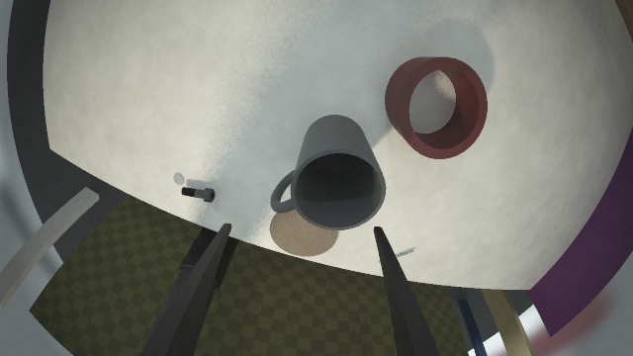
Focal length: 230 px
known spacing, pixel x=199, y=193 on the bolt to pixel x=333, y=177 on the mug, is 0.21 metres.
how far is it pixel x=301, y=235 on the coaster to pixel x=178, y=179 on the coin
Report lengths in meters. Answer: 0.227
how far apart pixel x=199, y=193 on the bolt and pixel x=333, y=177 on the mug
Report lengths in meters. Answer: 0.21
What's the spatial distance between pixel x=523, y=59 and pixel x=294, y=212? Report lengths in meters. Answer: 0.438
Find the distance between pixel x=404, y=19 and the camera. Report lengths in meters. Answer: 0.216
